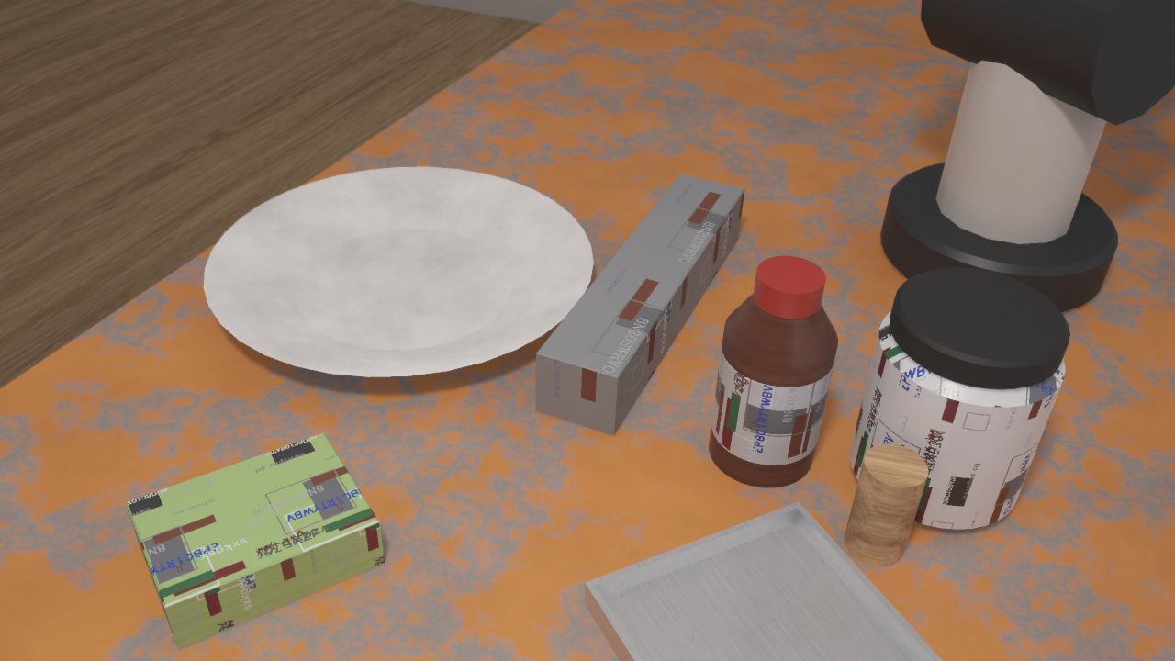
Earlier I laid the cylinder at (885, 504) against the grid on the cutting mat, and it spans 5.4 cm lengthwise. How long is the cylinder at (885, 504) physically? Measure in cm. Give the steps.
Real size = 5.4 cm, as given
No estimate is needed, so the answer is 5.4 cm.
